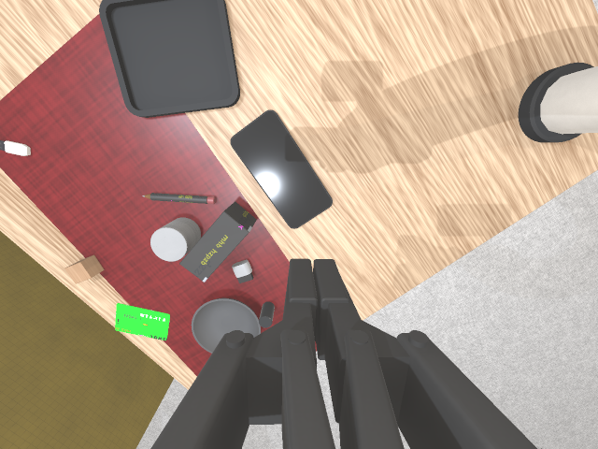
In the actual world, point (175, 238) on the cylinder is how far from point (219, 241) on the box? 60 millimetres
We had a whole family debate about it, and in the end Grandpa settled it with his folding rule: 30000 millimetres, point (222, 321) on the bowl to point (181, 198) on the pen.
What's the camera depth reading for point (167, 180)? 359 millimetres
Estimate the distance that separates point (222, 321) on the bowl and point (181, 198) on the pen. About 207 millimetres, going by the photo. Is 30000 millimetres a typo?
